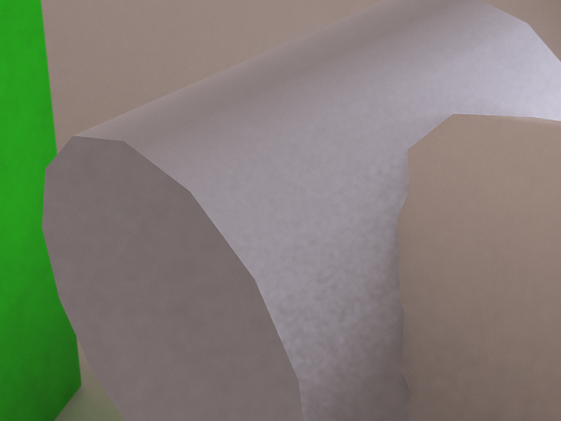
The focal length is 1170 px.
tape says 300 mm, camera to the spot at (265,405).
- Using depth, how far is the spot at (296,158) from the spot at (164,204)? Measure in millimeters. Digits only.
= 36
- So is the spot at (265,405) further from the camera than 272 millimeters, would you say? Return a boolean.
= True
